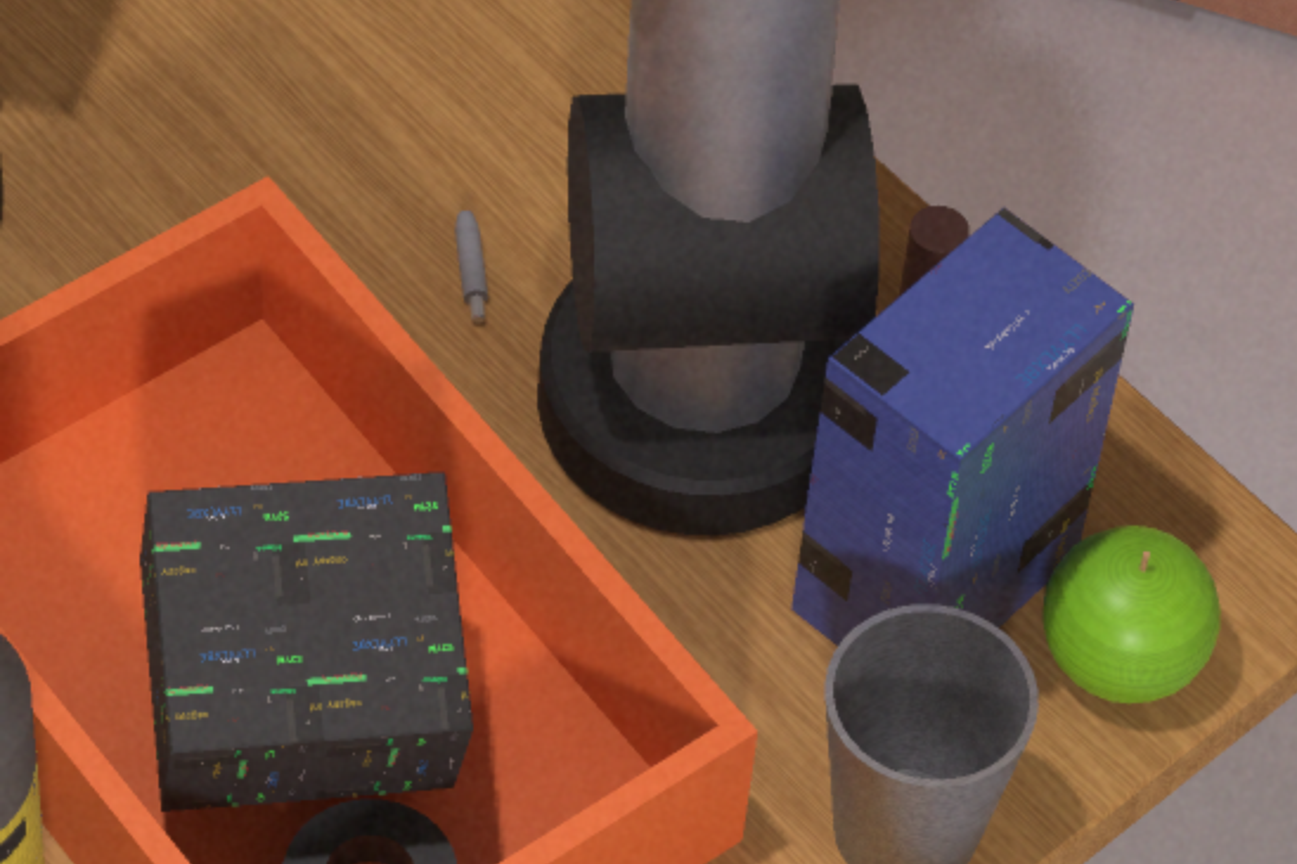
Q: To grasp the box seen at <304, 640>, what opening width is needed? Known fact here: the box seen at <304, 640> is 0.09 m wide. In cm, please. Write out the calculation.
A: Real size = 9.0 cm (as stated)
So the width is 9.0 cm.
